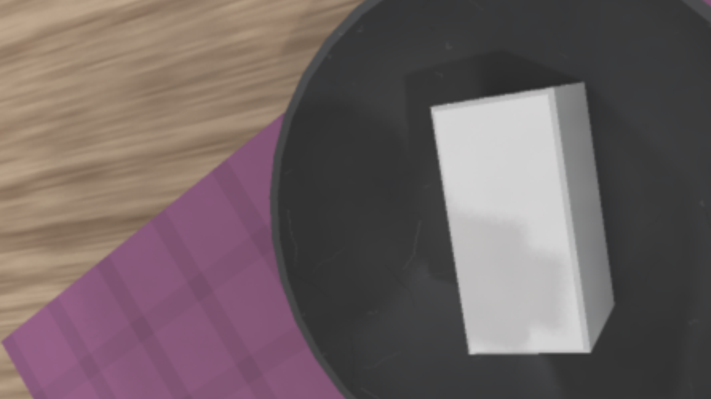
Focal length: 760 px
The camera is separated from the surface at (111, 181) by 33.5 cm.
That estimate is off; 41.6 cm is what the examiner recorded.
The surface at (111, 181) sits 41.6 cm from the camera.
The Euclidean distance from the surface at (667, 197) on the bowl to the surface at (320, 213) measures 13.8 cm.
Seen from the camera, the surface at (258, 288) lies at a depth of 38.3 cm.
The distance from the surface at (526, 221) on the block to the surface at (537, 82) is 7.3 cm.
